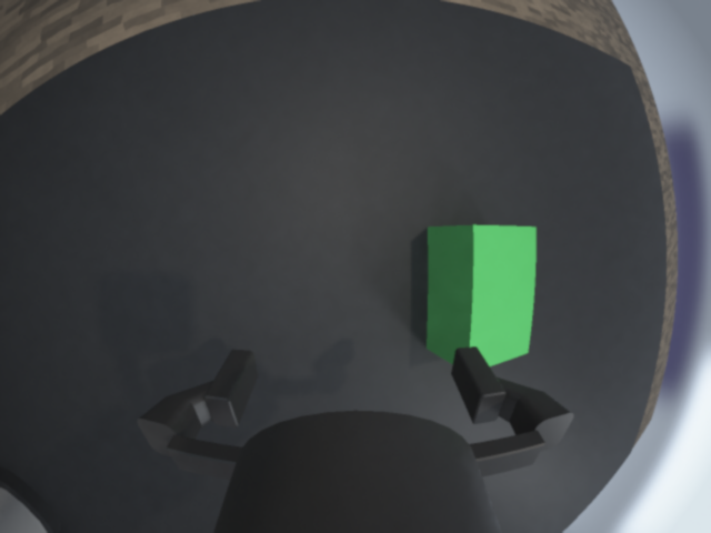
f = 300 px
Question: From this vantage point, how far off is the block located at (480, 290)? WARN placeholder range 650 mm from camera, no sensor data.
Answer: About 146 mm

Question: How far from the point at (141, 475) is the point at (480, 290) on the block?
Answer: About 251 mm

